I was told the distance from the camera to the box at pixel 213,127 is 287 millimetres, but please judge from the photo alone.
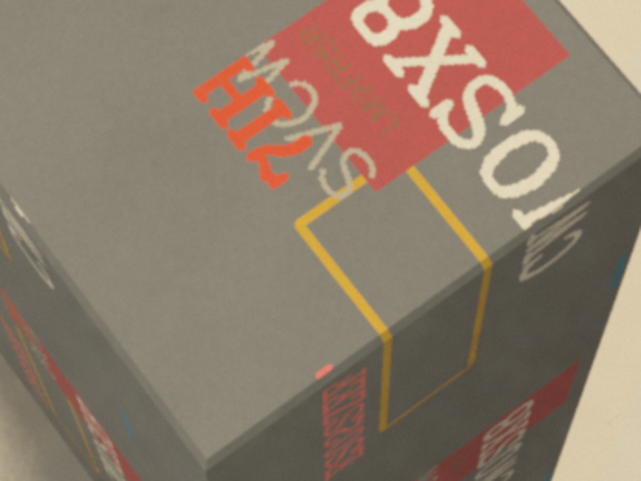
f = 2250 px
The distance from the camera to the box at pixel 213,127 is 247 millimetres.
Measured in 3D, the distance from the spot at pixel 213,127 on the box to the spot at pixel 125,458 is 81 millimetres.
